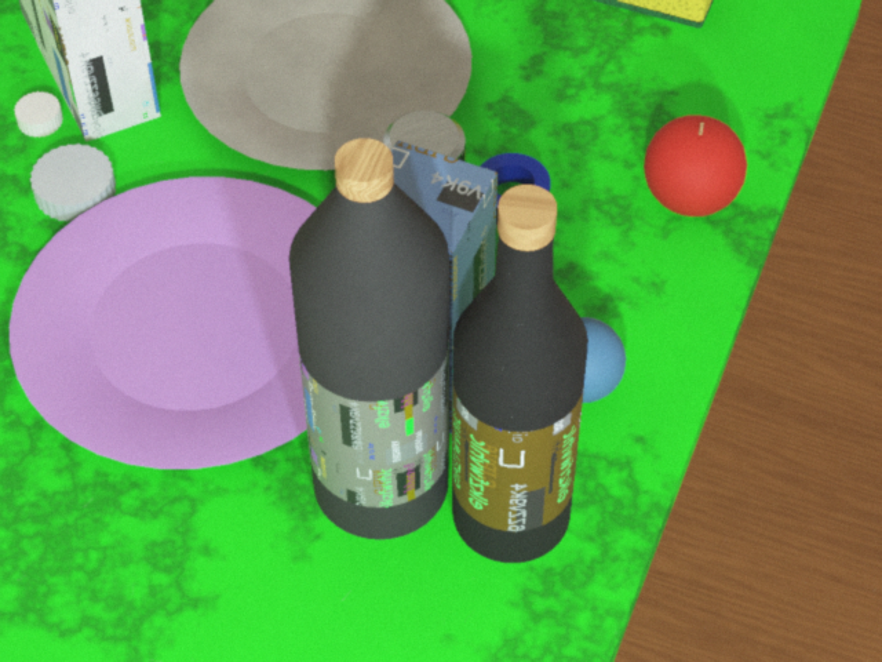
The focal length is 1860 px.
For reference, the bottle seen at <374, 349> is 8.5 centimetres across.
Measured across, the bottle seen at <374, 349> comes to 8.5 centimetres.
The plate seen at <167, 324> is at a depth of 127.5 centimetres.
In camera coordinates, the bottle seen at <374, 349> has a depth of 101.3 centimetres.
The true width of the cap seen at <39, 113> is 3.4 centimetres.
